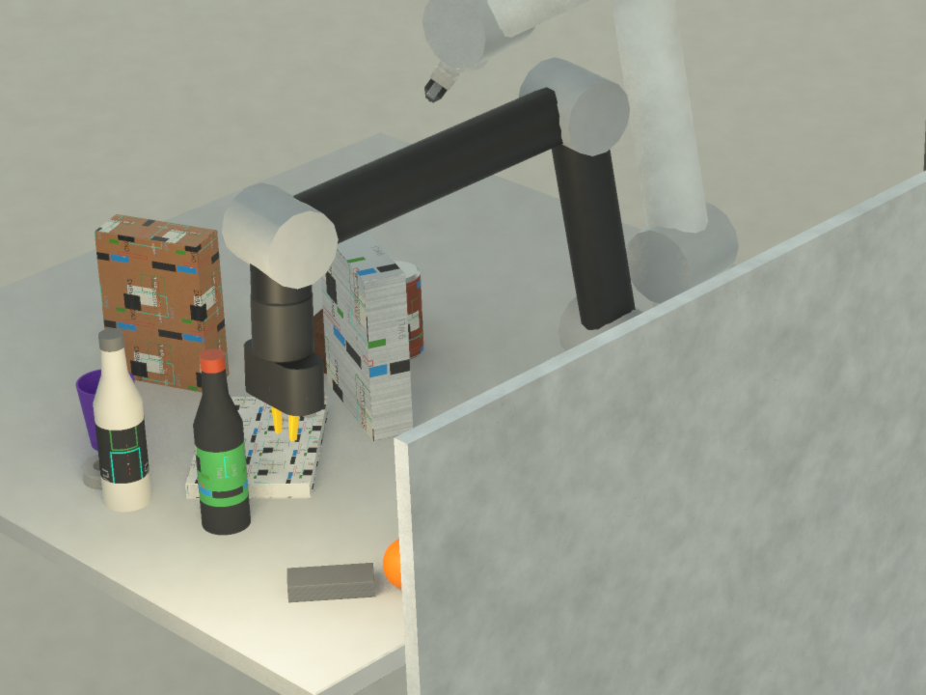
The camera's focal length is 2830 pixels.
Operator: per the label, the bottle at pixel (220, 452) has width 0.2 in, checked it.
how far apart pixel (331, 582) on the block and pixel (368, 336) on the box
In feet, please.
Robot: About 1.3 feet.
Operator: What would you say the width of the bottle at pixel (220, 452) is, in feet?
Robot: Roughly 0.2 feet. The 0.2 in figure must have the wrong number or unit.
